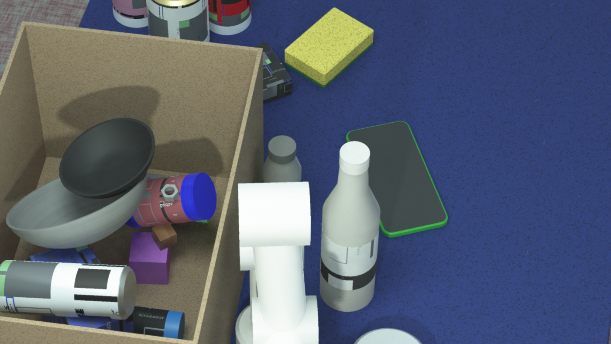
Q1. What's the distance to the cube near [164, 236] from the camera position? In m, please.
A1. 1.78 metres

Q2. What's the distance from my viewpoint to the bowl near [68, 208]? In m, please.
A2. 1.77 metres

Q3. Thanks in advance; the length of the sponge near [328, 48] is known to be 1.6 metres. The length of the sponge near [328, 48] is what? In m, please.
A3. 1.6 metres can't be right. It looks like about 0.1 metres.

